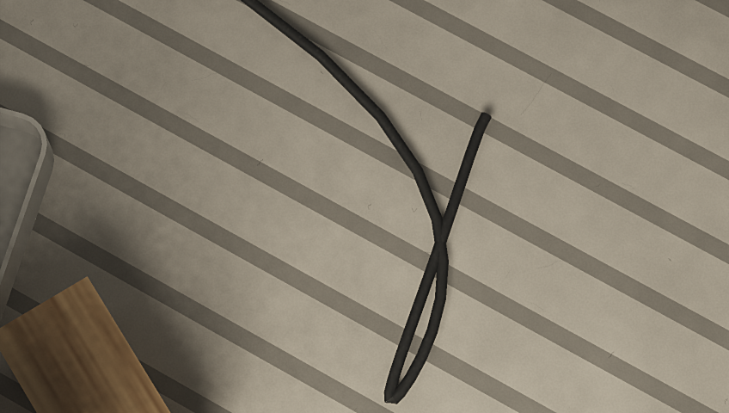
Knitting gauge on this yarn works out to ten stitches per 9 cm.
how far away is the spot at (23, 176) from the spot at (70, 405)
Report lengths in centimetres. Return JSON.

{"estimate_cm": 13.9}

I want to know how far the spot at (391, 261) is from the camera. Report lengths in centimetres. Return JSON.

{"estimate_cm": 99.1}

